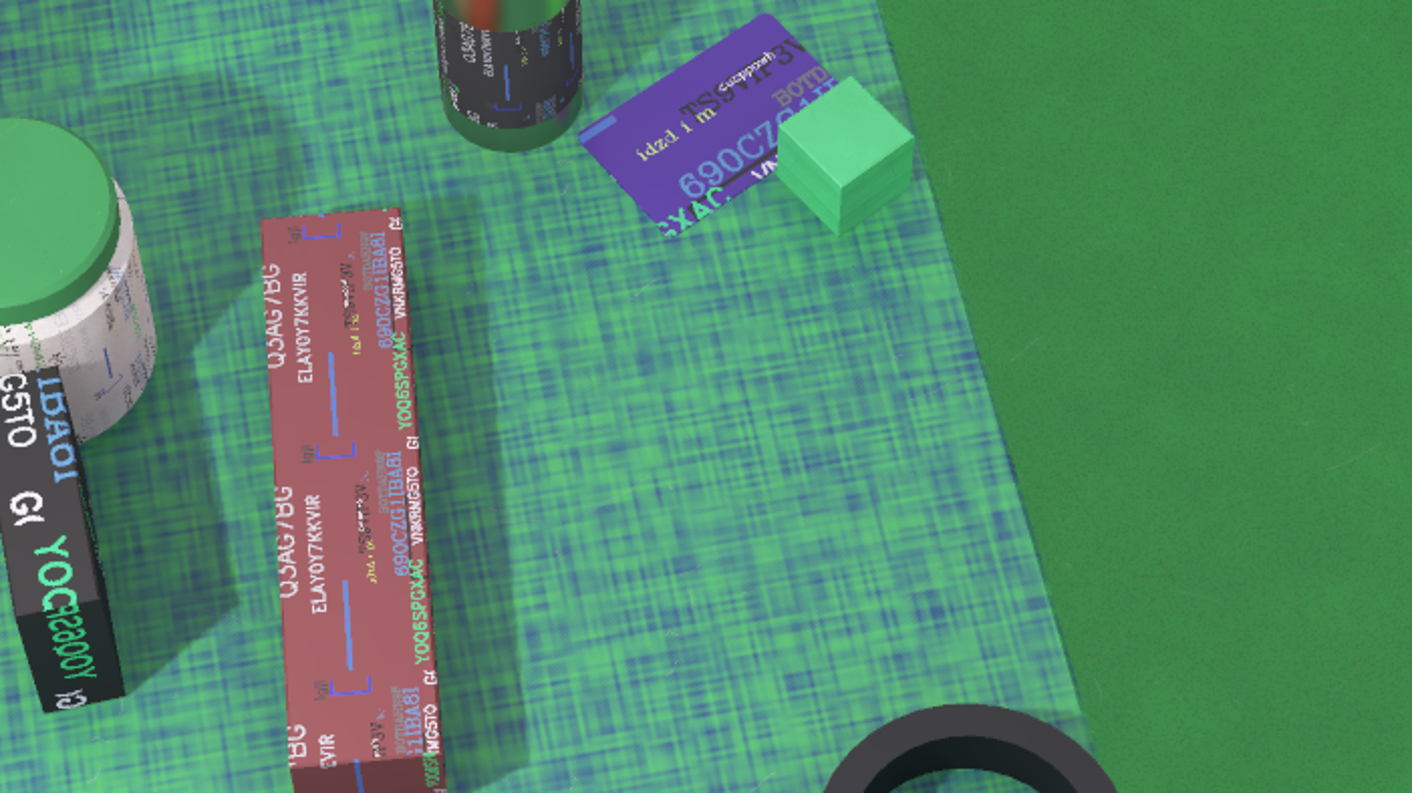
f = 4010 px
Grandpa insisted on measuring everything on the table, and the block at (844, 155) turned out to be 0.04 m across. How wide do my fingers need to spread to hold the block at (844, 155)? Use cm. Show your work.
Actual span = 4.0 cm (from the question)
Answer: 4.0 cm
